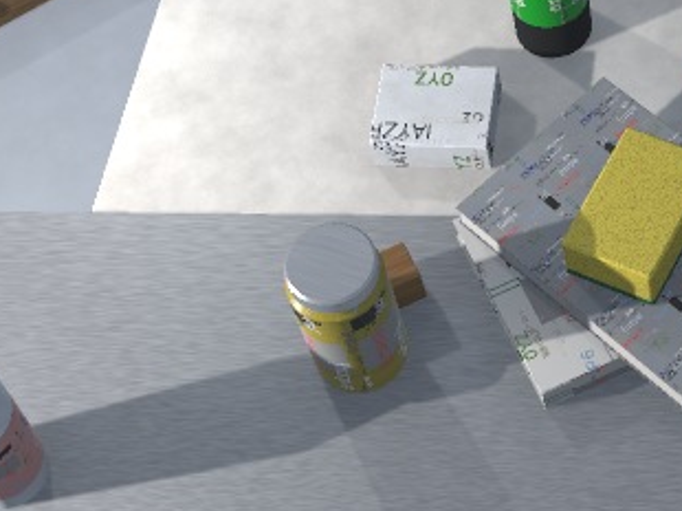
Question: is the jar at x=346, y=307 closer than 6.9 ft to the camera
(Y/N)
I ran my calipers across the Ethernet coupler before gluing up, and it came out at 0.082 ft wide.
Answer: Y.

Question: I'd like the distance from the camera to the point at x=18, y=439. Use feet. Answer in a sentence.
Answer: The depth is 4.7 ft.

